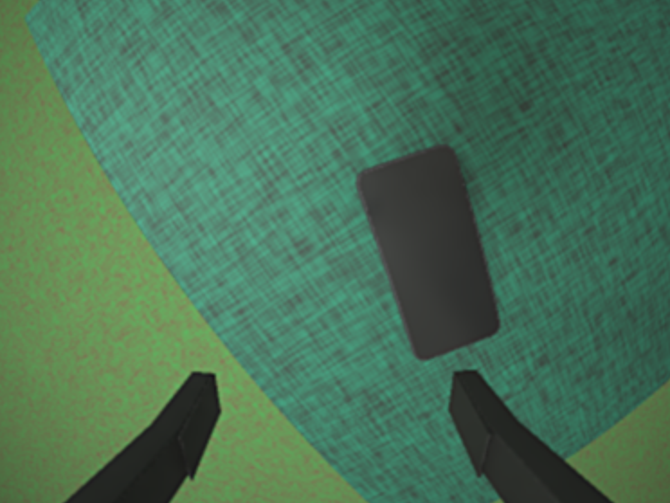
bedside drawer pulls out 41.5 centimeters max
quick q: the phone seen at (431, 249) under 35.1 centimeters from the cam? yes
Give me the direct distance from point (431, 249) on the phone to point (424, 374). 10.1 centimeters
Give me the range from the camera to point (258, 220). 26.3 centimeters
